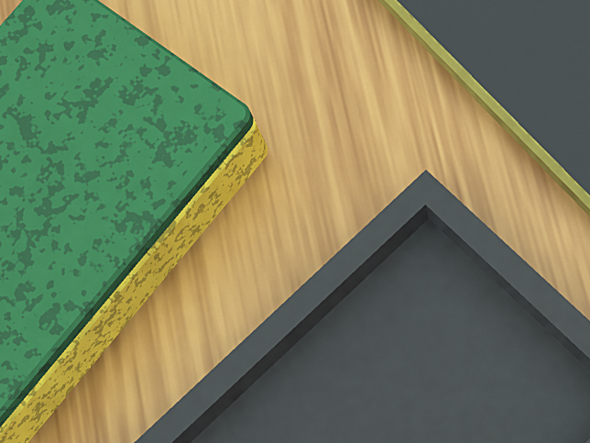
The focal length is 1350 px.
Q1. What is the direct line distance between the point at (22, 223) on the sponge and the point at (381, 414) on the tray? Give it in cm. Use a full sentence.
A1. From the point at (22, 223) on the sponge to the point at (381, 414) on the tray it is 10.1 centimeters.

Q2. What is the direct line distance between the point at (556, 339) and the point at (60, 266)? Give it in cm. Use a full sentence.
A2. The 3D distance between the point at (556, 339) and the point at (60, 266) comes to 12.3 centimeters.

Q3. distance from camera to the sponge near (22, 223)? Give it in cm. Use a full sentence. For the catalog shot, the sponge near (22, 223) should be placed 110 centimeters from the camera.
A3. In camera coordinates, the sponge near (22, 223) has a depth of 33.7 centimeters.

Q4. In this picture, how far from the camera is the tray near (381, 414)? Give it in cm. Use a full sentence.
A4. Along the camera's viewing axis, the tray near (381, 414) is 33 centimeters out.

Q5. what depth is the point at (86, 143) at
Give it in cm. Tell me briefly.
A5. The depth of the point at (86, 143) is 34.2 centimeters.

